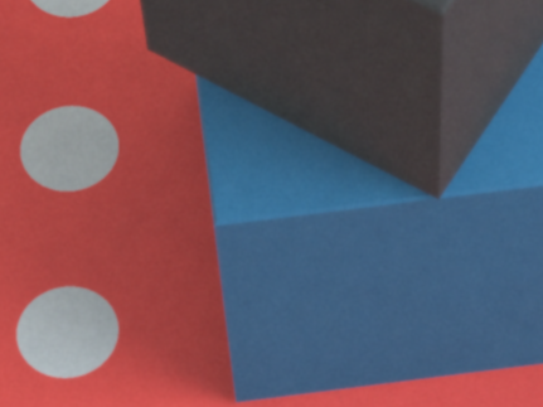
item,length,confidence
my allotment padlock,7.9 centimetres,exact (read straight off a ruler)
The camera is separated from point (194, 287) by 42 centimetres.
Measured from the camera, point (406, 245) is 37 centimetres away.
